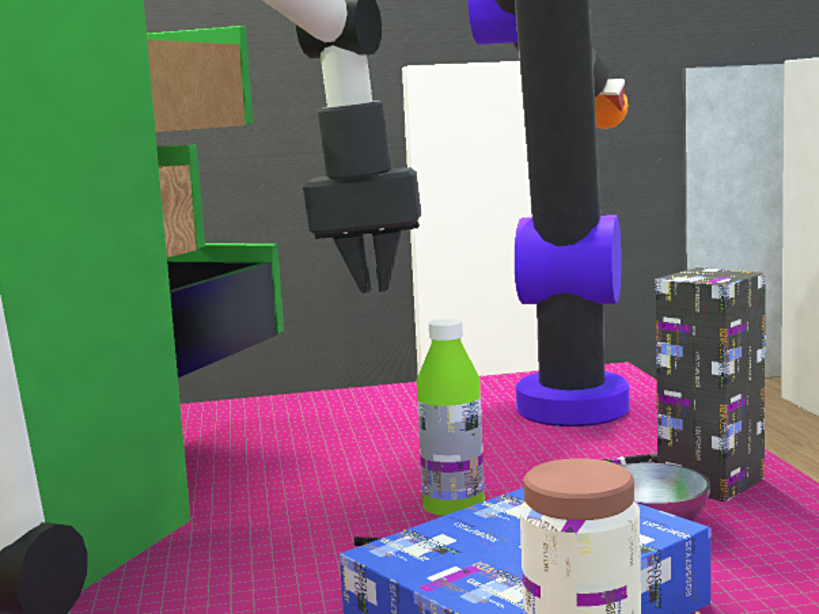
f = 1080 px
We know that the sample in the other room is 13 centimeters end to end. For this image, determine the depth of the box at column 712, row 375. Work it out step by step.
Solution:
Physical size ≈ 20.3 cm
Edge pixels: (711, 269), (711, 497)
Apparent size = 497 - 269 = 228 px
Depth = focal length · physical size / apparent size = 1080 · 20.3 / 228 = 96.2 cm
